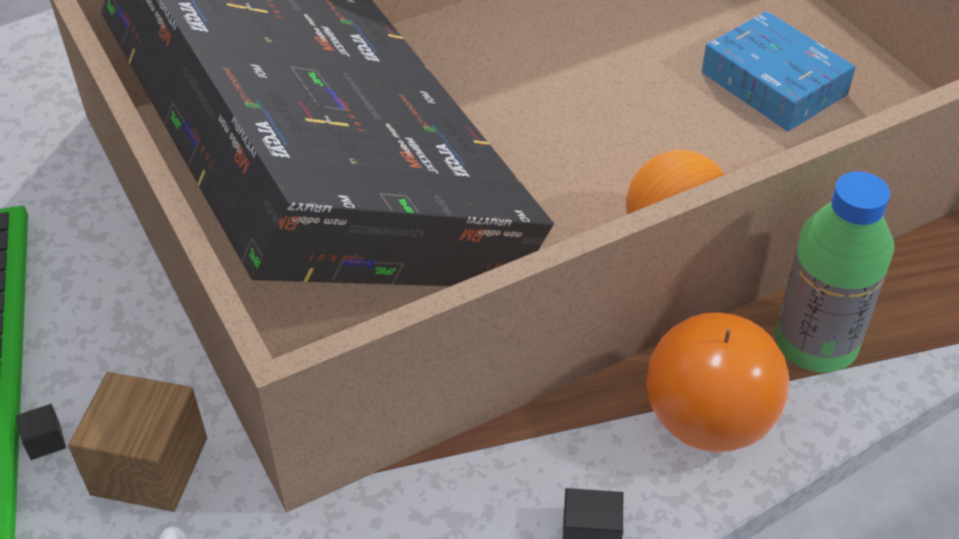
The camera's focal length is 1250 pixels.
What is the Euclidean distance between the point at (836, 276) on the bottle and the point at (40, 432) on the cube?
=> about 47.5 centimetres
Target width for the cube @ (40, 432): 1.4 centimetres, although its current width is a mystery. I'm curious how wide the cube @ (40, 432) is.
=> about 2.3 centimetres
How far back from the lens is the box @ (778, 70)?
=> about 94.2 centimetres
